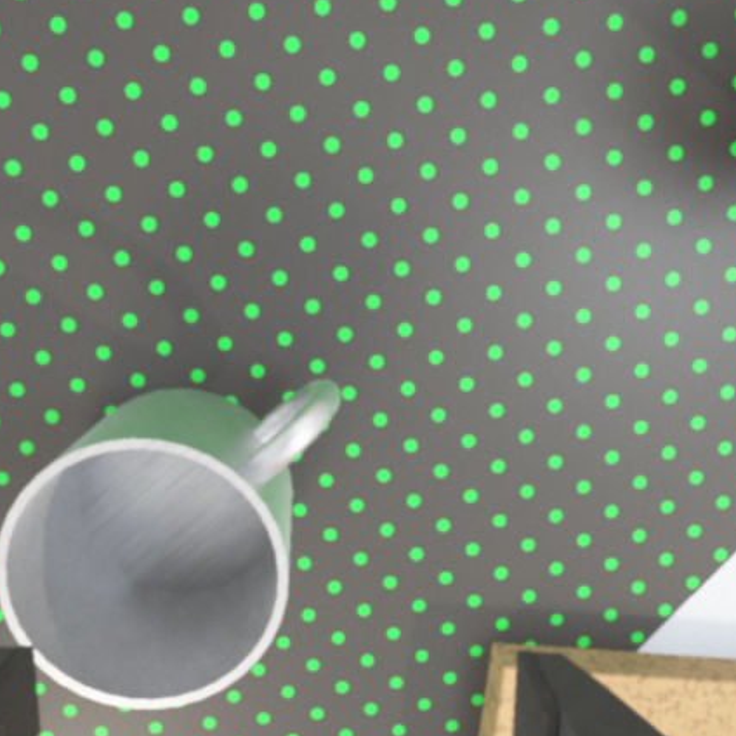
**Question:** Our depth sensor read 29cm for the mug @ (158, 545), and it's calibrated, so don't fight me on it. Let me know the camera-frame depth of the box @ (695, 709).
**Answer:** 30.3cm.

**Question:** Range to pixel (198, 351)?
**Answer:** It's 28.3cm away.

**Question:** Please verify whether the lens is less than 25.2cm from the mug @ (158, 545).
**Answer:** no

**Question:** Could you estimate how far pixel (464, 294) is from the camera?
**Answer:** The depth is 28.8cm.

